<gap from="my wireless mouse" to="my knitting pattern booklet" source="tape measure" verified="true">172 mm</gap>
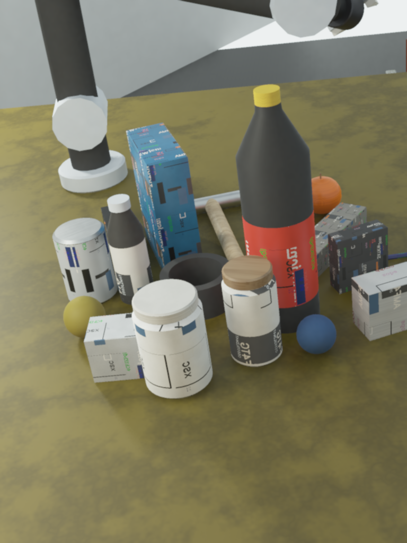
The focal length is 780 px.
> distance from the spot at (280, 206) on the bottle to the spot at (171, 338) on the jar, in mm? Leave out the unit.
200
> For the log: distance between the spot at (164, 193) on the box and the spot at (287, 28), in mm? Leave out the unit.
350
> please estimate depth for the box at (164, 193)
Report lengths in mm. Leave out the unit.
1084
